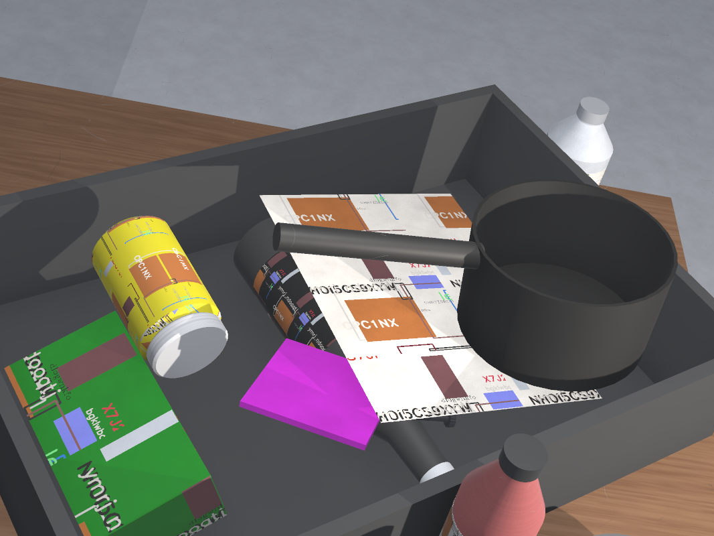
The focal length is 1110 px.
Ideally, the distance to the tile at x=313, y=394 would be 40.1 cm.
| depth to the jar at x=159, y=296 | 84.7 cm |
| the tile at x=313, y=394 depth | 86.5 cm |
